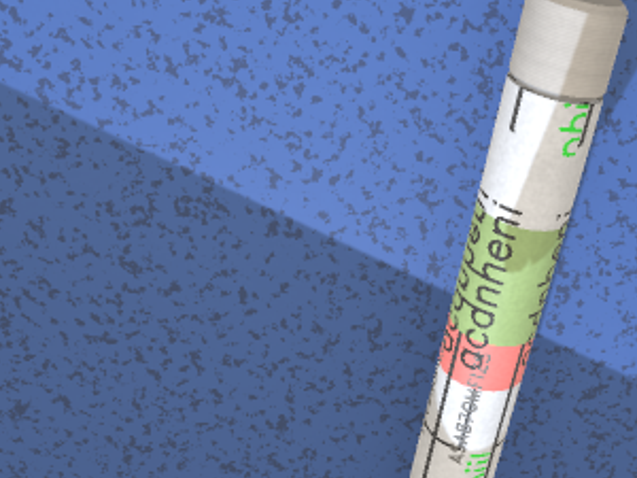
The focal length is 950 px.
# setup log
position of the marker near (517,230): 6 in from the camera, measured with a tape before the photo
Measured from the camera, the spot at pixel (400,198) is 7 in away.
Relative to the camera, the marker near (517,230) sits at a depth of 6 in.
